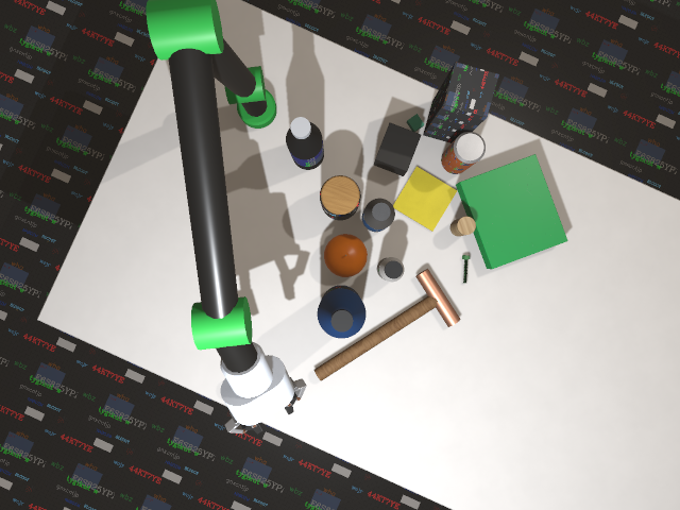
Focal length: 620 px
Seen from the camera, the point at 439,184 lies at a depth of 115 cm.
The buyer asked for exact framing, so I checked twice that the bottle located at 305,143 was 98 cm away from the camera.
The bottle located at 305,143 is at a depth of 98 cm.
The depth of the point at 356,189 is 104 cm.
